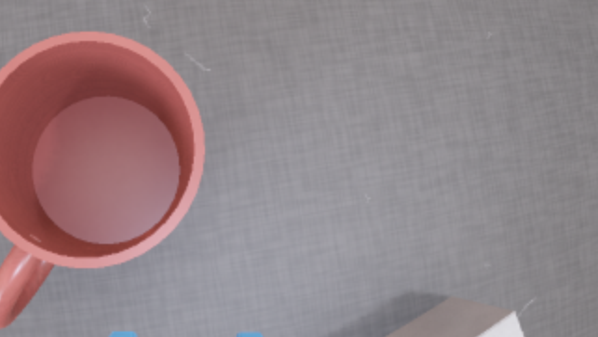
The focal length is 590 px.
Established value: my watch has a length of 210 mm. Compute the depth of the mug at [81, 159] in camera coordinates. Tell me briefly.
246 mm from the camera.

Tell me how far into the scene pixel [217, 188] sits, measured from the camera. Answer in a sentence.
The depth is 264 mm.

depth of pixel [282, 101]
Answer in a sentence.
That's 275 mm.

